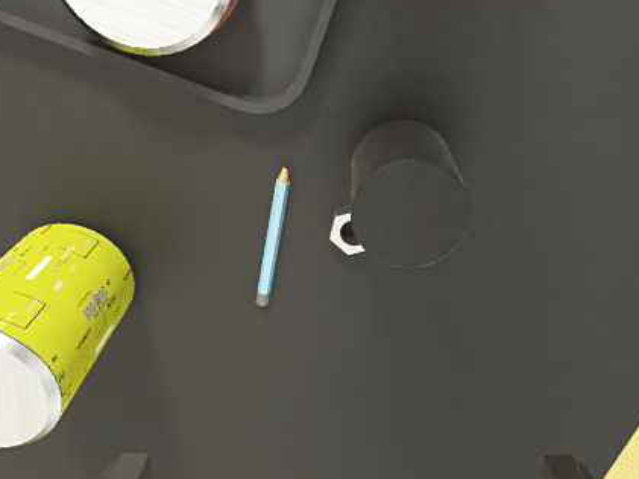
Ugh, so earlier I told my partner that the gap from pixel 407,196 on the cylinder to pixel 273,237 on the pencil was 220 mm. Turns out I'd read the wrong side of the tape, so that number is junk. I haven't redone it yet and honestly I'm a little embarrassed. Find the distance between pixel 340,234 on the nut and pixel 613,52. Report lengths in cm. 17.5
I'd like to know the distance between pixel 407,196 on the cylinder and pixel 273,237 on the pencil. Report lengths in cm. 10.6
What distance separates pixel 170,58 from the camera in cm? 30.5
